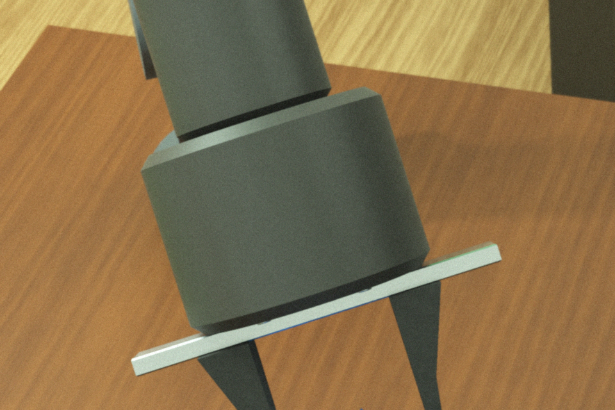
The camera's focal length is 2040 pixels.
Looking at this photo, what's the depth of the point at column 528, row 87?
2362 millimeters

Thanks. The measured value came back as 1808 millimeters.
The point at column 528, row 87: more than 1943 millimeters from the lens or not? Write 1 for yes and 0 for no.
0

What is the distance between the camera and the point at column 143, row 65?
798 millimeters

